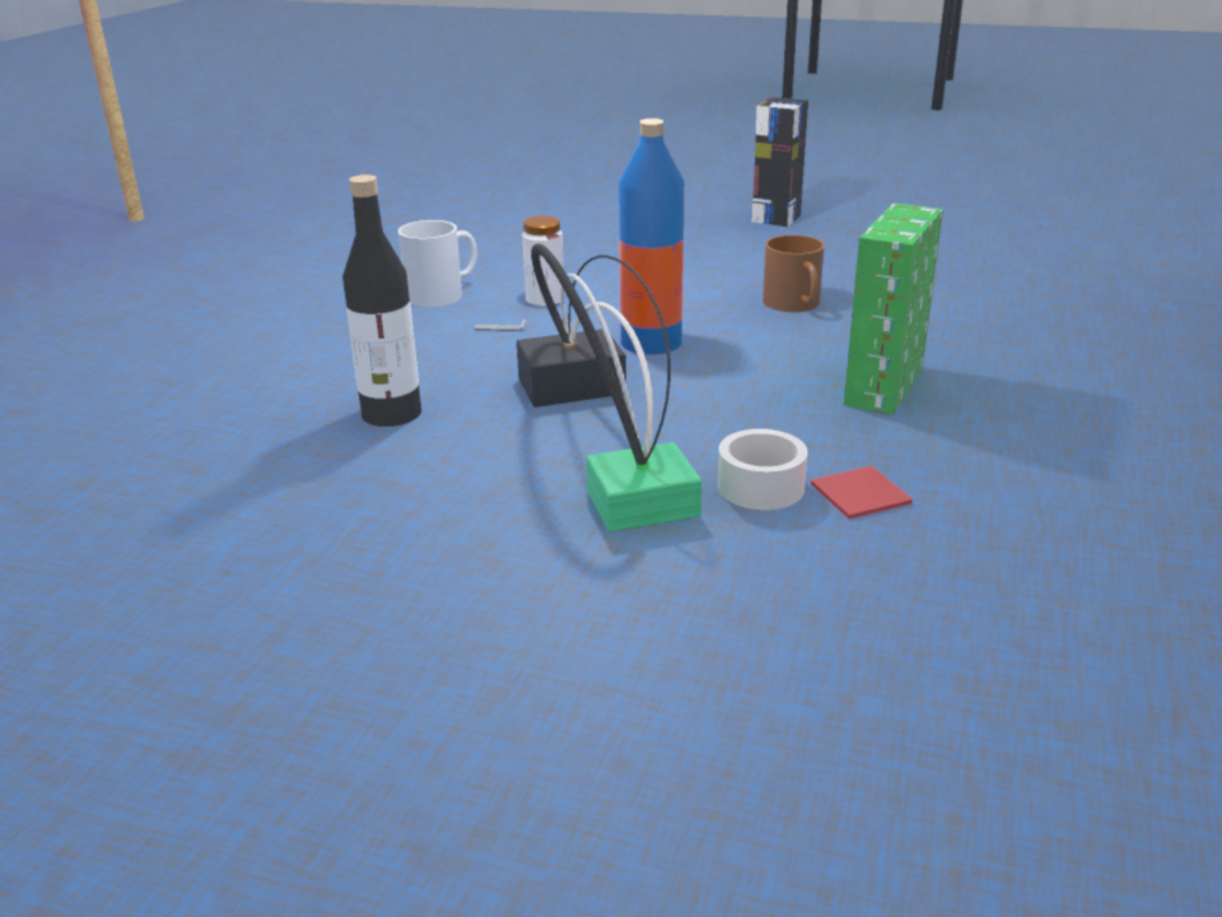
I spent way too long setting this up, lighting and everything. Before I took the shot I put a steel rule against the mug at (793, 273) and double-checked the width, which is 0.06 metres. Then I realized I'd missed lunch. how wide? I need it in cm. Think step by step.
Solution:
True size ≈ 6.0 cm (as stated)
So the width is 6.0 cm.
